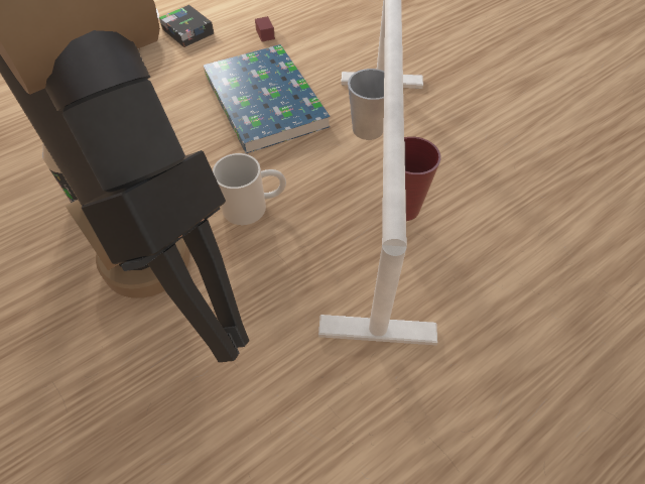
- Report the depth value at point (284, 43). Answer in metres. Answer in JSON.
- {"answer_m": 1.082}
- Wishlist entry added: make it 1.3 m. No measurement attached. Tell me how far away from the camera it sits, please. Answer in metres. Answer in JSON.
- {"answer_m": 1.082}
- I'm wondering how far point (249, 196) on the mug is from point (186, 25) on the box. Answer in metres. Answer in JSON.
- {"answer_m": 0.533}
